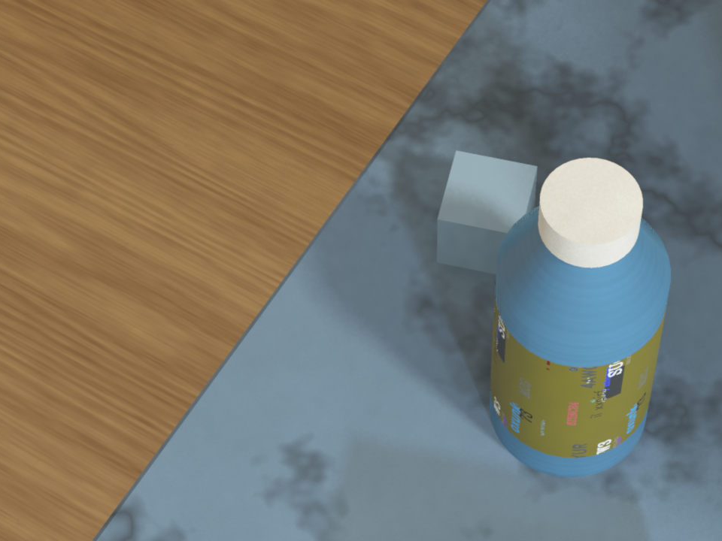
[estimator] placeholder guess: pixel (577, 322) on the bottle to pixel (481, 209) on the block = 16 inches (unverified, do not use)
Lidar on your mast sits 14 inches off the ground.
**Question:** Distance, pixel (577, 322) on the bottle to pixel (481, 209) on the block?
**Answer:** about 4.4 inches

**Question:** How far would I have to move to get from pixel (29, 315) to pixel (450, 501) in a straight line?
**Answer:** about 35.9 inches

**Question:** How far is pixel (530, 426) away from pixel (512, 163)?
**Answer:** about 4 inches

